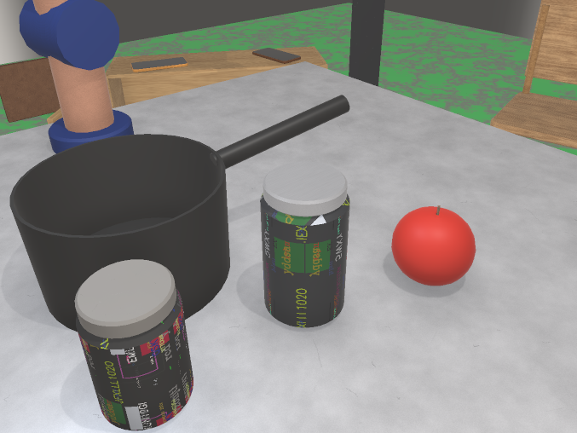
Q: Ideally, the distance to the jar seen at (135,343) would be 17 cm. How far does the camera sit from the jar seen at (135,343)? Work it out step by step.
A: True size ≈ 6.9 cm
Endpoints: (86, 359), (185, 330)
Apparent size = √((185 - 86)² + (359 - 330)²) = 103 px
Focal length ≈ 500 px
Depth = focal length · true size / apparent size = 500 · 6.9 / 103 = 33.5 cm
